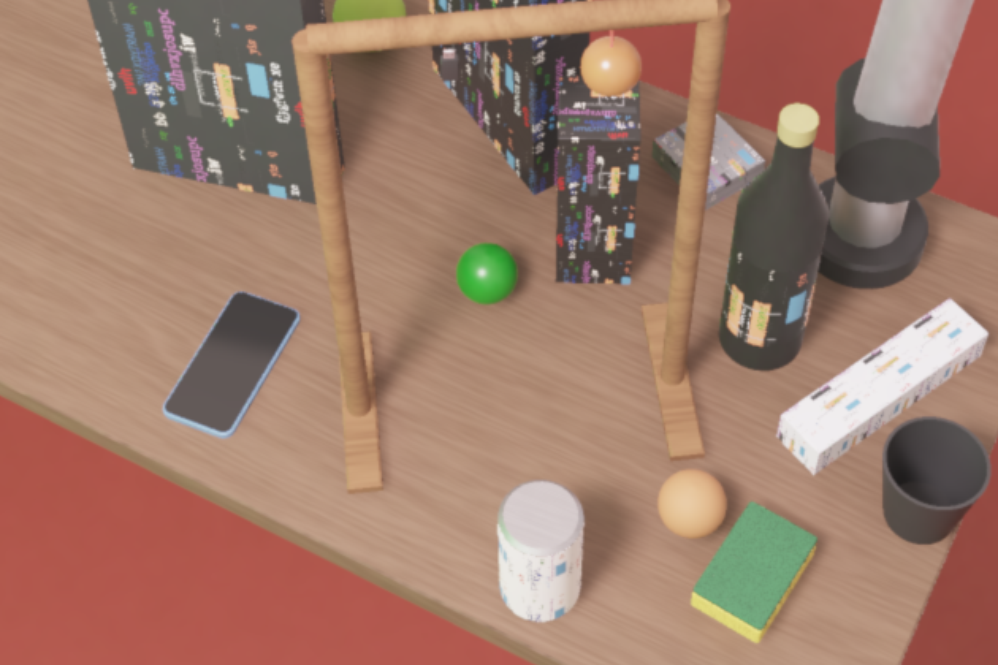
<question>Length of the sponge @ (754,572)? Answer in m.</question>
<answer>approx. 0.1 metres</answer>
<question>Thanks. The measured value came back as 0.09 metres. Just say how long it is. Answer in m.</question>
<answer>0.09 metres</answer>
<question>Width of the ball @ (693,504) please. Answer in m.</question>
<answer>approx. 0.05 metres</answer>
